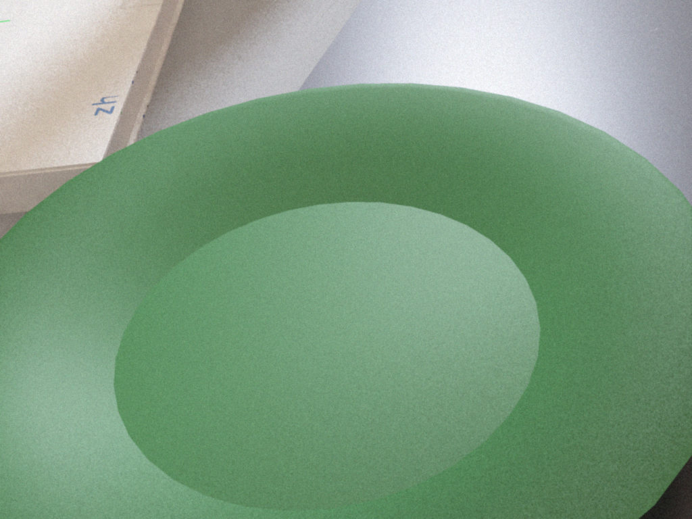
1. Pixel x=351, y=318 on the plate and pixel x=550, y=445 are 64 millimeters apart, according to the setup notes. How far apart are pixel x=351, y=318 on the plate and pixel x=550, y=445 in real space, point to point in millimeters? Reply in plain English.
64 millimeters, going by the figure you gave.
